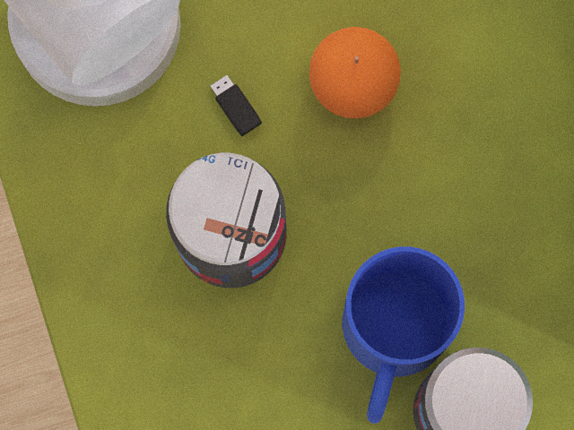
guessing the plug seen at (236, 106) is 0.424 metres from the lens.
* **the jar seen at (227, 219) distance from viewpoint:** 1.068 metres
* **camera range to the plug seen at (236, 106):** 1.185 metres
